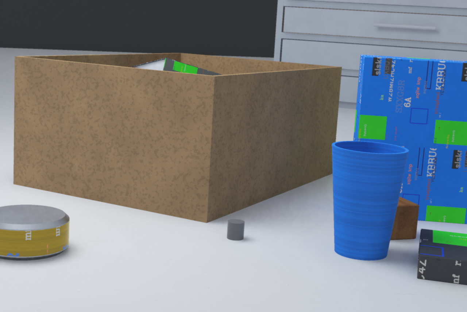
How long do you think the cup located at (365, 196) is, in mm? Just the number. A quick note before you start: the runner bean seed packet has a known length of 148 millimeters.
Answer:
129
